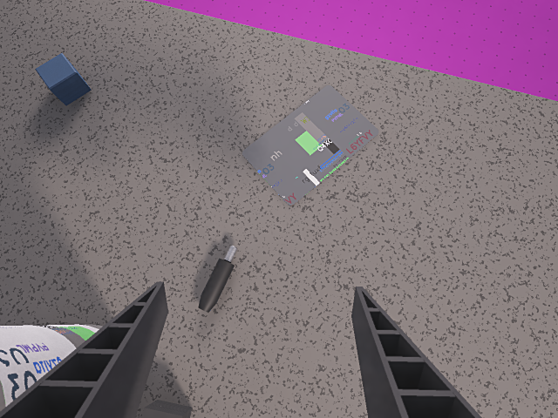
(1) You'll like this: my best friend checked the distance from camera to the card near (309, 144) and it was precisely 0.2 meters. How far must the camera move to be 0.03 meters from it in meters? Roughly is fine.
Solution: Going by the figure you gave, it's 0.17 meters.
